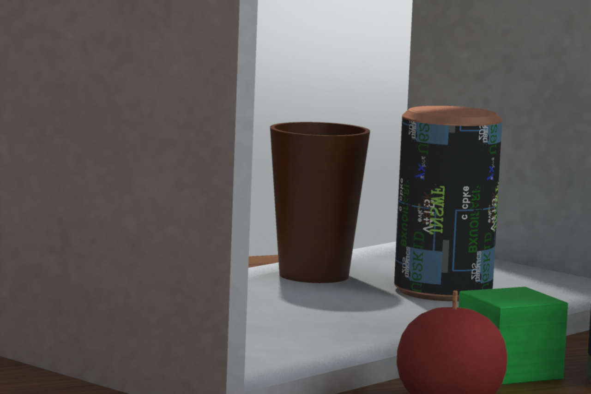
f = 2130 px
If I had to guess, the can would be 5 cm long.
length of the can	13 cm.
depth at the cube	124 cm.
